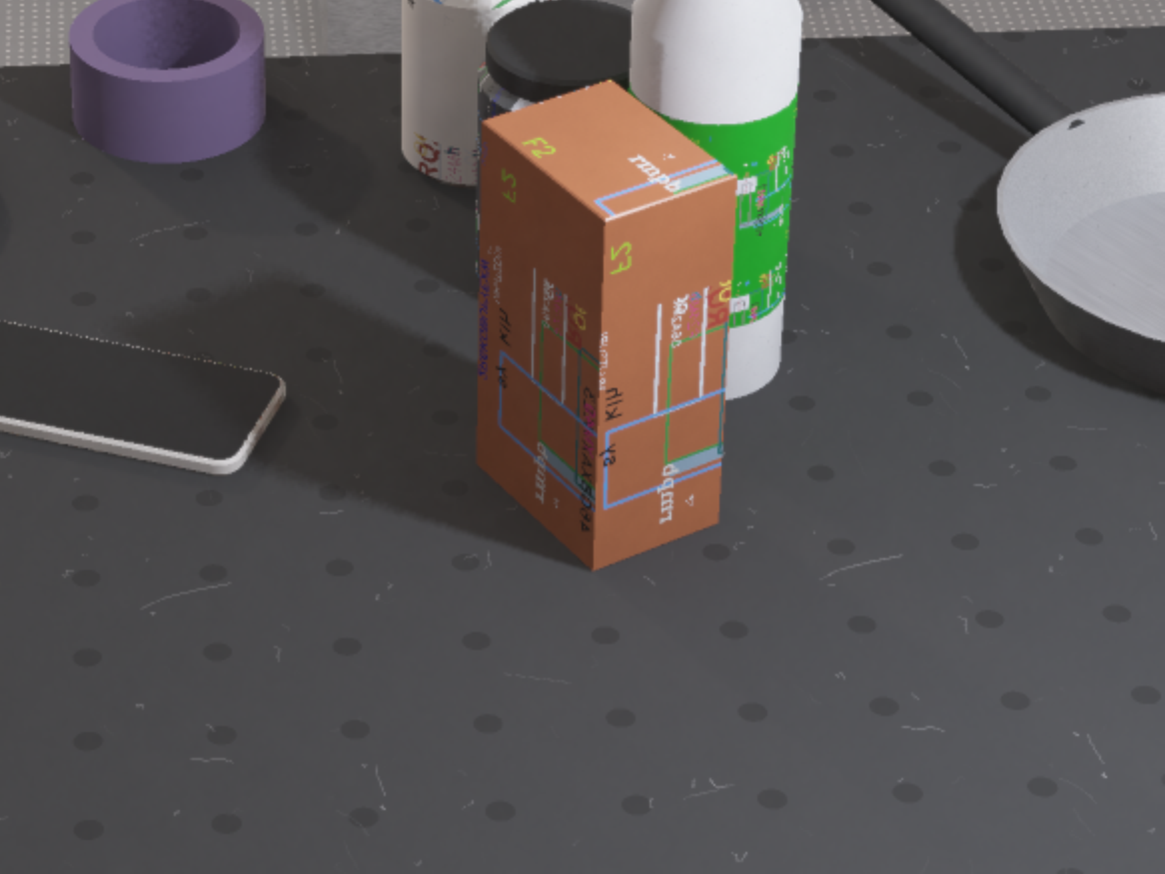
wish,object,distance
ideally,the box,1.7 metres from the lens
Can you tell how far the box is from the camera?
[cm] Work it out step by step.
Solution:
Actual size ≈ 21.2 cm
Opposite edges: (602, 567), (610, 81)
Size in pixels = √((610 - 602)² + (567 - 81)²) = 486 px
Focal length ≈ 4010 px
Depth = focal length · actual size / size in pixels = 4010 · 21.2 / 486 = 174.9 cm
